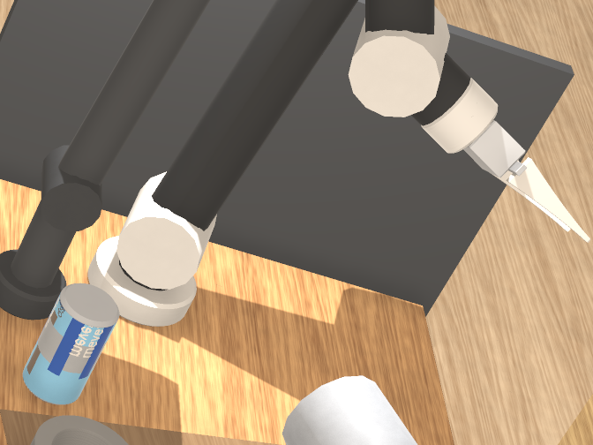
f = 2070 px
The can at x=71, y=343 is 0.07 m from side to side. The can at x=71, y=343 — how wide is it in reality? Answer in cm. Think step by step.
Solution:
Actual span = 7.0 cm (from the question)
There's nothing to calculate: the width is 7.0 cm.
